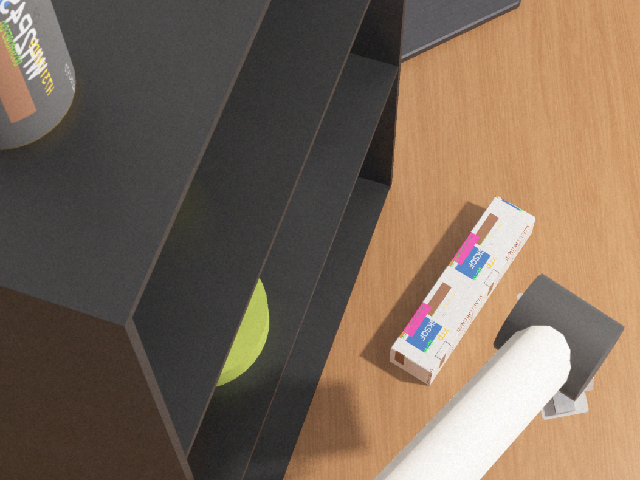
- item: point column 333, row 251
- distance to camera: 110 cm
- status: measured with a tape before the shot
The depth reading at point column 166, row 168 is 50 cm.
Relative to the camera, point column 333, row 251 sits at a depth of 110 cm.
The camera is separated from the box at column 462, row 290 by 106 cm.
